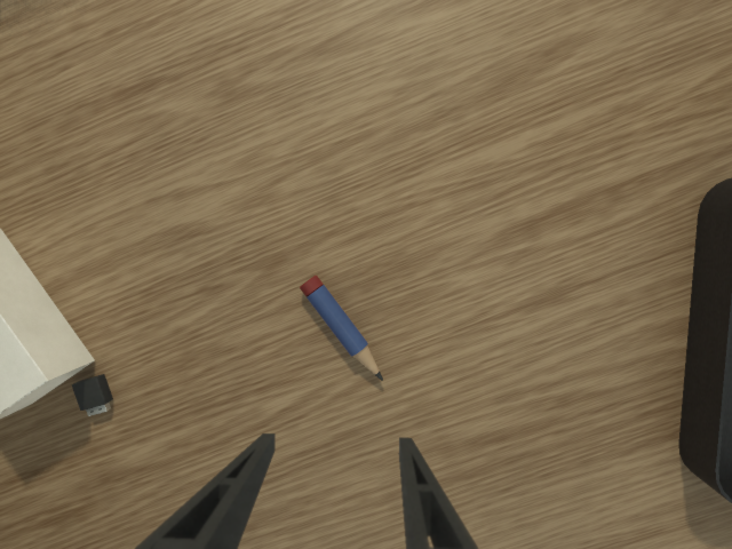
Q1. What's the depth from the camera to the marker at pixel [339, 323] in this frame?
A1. about 0.361 meters

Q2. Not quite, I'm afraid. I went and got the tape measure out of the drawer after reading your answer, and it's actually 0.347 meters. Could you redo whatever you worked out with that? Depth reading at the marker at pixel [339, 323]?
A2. 0.347 meters

